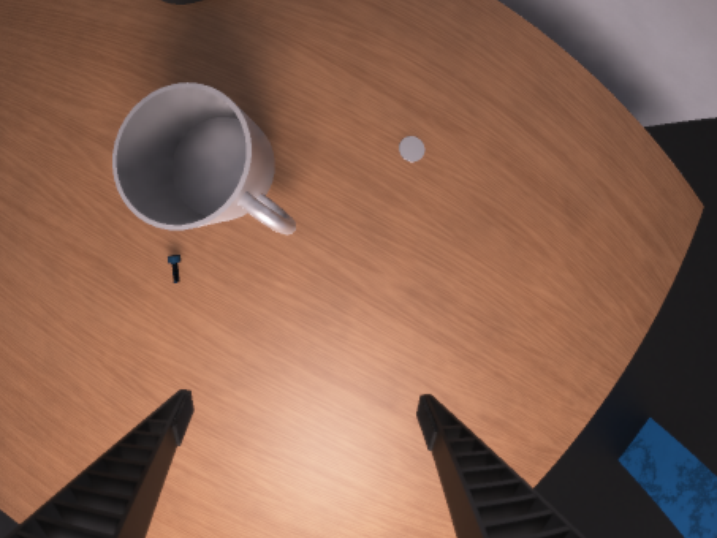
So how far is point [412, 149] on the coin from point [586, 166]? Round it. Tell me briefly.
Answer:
17 centimeters
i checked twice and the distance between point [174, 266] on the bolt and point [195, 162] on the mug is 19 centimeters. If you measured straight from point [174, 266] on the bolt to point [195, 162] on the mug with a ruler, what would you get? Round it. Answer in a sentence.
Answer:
That's given as 19 centimeters.
